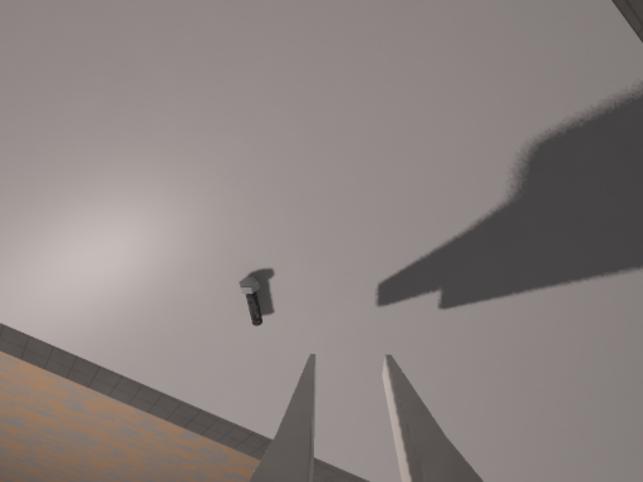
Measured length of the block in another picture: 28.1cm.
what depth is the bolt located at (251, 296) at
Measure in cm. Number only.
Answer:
14.6
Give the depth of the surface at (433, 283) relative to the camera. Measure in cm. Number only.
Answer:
14.5
